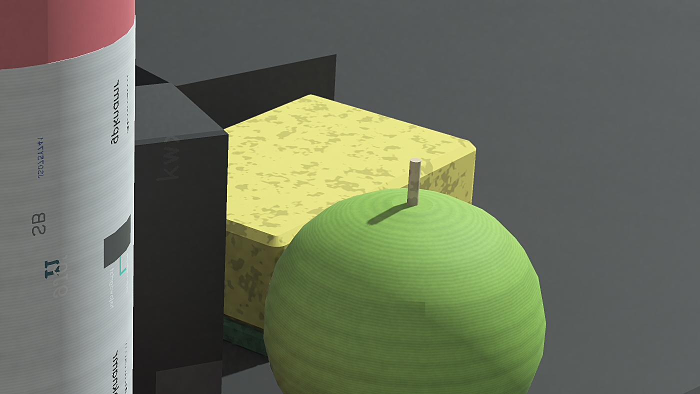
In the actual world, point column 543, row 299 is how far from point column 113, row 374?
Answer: 186 mm
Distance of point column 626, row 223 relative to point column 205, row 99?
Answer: 129 mm
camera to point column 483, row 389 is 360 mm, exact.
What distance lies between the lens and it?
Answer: 360 mm
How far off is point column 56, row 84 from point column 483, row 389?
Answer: 119 mm
